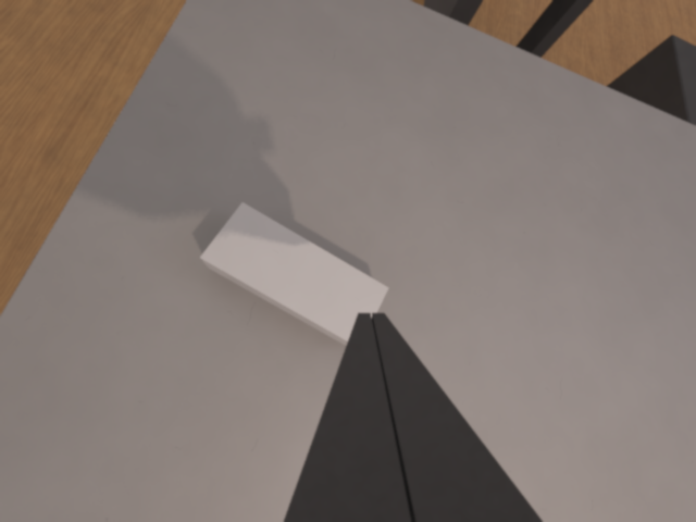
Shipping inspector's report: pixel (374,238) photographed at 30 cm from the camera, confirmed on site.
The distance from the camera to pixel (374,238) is 30 cm.
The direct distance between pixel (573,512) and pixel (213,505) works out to 31 cm.
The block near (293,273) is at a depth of 24 cm.
